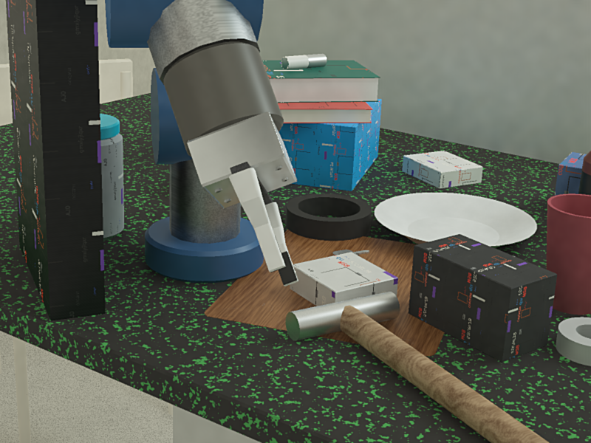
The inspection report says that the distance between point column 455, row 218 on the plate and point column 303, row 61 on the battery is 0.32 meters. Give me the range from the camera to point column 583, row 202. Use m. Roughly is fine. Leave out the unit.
1

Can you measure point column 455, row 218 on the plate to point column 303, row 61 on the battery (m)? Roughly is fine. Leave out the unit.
0.32

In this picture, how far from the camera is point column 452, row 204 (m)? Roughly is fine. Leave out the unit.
1.24

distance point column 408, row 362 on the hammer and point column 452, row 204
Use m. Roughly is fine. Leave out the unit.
0.46

